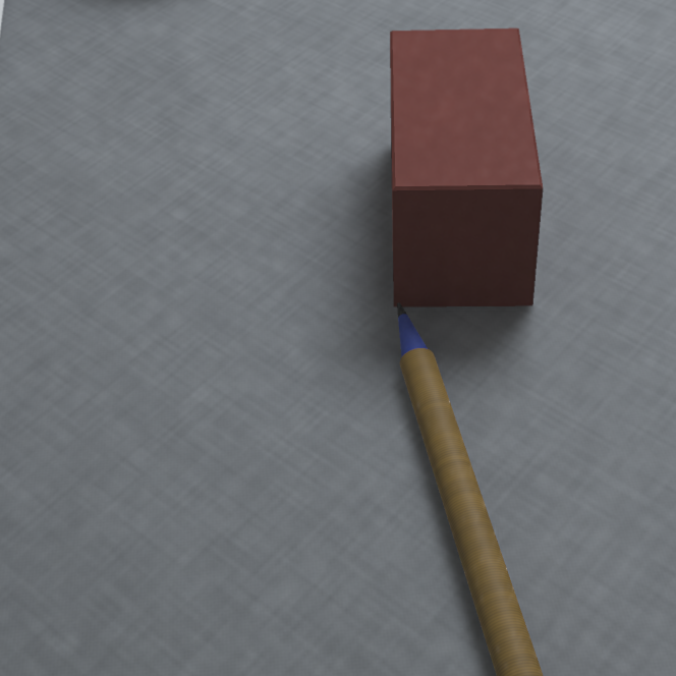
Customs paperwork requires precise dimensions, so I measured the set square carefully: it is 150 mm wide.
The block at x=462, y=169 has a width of 36 mm.
